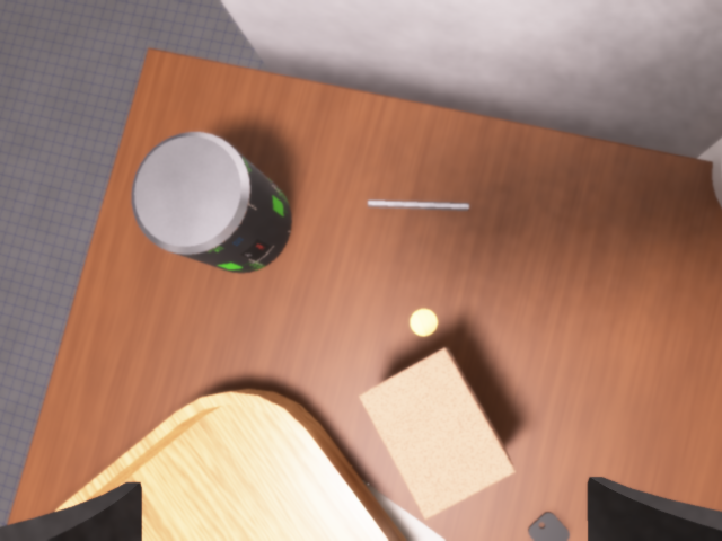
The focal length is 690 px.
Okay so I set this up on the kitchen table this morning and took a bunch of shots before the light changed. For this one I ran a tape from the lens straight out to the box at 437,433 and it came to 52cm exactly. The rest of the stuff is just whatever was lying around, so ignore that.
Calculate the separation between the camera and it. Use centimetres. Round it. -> It's 52cm away.
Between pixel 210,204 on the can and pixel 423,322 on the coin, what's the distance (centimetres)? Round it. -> Straight line: 23cm.
